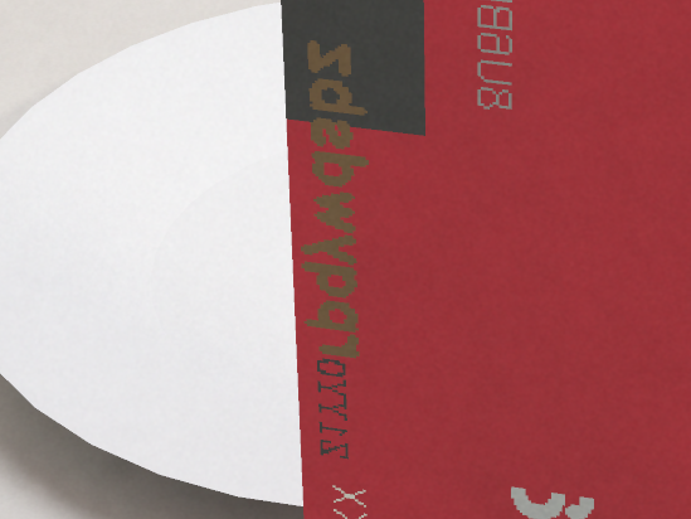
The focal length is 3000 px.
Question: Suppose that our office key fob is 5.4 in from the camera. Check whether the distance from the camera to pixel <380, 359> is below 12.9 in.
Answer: No.

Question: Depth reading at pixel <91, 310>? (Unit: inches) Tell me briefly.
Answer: 24.8 in from the camera.

